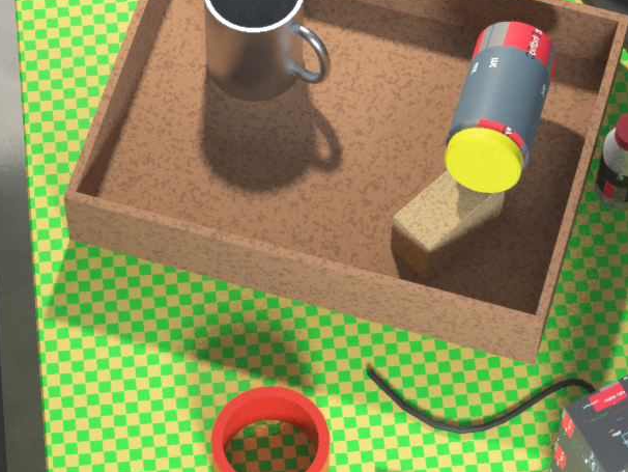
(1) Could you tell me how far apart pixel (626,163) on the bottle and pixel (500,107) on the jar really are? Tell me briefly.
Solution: Somewhere around 12 cm.
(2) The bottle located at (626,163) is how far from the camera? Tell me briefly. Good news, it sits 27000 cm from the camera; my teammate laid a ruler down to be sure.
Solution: It looks closer to 223 cm, so I'd double-check that 27000 cm.
